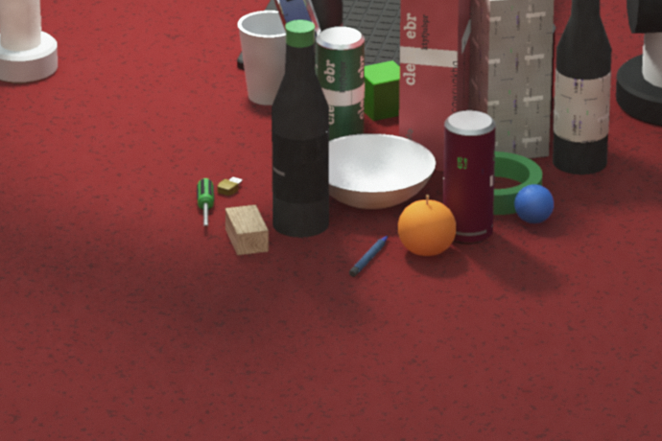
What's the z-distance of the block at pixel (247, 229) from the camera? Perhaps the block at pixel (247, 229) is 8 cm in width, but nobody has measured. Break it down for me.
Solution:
Real size ≈ 4.1 cm
Opposite edges: (228, 232), (266, 227)
Size in the image = √((266 - 228)² + (232 - 227)²) = 38 px
Focal length ≈ 3190 px
Distance from the camera = focal length × real size / size in the image = 3190 × 4.1 / 38 = 344.2 cm
